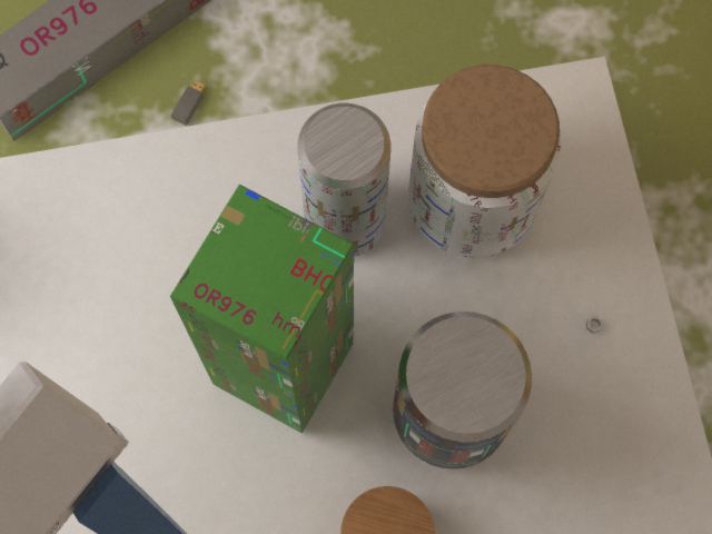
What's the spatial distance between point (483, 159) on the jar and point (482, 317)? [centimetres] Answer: 9.1 cm
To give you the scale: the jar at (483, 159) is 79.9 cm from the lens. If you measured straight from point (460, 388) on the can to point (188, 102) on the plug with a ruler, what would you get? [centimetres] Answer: 31.9 cm
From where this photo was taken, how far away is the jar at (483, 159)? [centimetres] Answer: 79.9 cm
